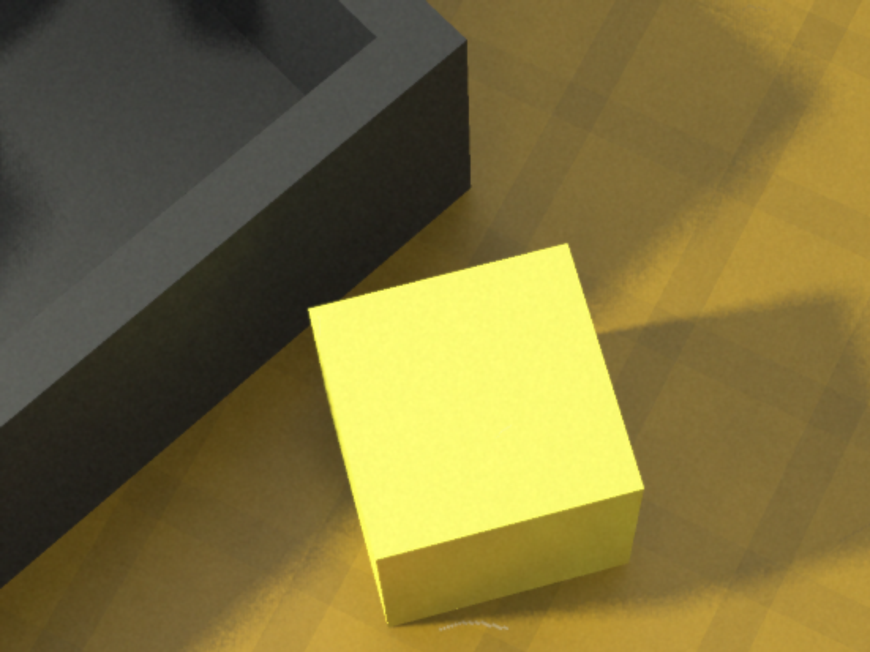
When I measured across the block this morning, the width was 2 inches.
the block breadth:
2 inches
